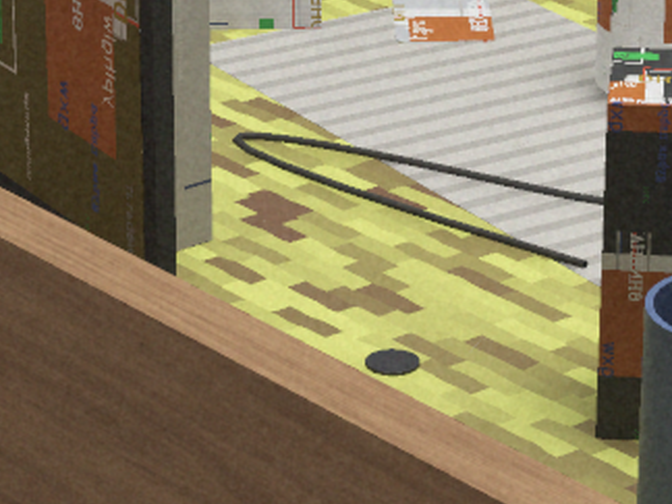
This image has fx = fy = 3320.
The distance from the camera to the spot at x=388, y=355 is 1.43 m.
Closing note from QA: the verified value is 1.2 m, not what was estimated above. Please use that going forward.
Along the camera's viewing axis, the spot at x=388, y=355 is 1.2 m out.
